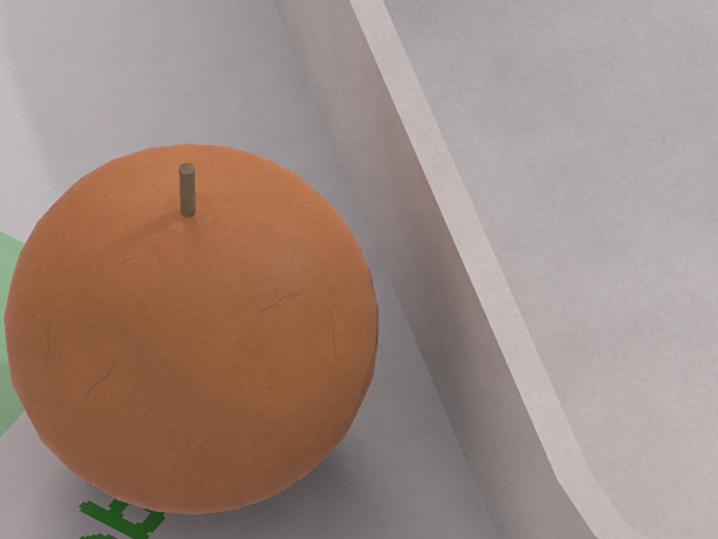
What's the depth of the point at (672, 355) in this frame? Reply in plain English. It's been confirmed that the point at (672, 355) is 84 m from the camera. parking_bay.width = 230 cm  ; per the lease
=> That 84 m doesn't fit this picture. I'd estimate 84.5 cm.
